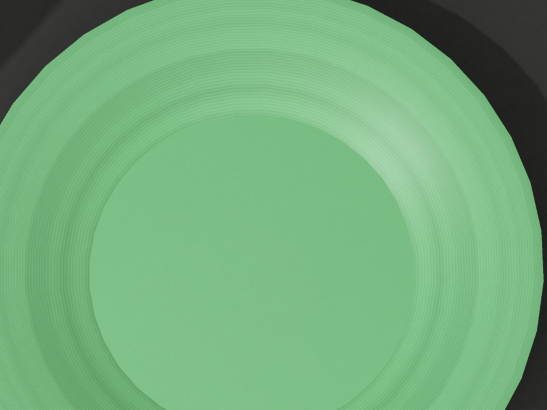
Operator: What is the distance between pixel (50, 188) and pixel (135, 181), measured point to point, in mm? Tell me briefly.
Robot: Just about 29 millimeters.
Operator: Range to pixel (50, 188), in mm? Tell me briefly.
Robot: The camera is 784 millimeters from pixel (50, 188).
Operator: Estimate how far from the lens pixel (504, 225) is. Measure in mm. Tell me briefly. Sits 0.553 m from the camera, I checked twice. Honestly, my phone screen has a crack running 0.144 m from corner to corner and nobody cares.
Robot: 553 millimeters from the camera.
